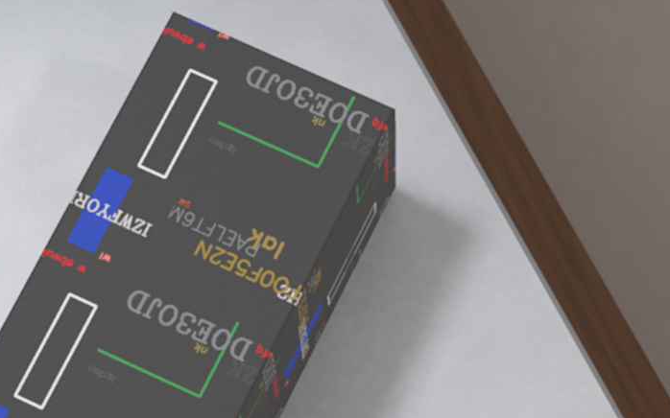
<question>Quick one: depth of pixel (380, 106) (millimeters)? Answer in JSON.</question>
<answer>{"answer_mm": 728}</answer>
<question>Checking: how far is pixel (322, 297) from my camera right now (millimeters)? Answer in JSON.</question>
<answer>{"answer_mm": 747}</answer>
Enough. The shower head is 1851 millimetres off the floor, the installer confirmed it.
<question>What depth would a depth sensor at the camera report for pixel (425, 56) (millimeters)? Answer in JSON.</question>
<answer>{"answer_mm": 1833}</answer>
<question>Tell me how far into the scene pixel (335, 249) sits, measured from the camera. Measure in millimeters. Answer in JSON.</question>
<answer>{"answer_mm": 734}</answer>
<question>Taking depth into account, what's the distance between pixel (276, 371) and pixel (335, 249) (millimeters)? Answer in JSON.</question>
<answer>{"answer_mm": 40}</answer>
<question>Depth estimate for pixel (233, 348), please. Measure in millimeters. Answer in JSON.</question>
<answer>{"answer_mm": 705}</answer>
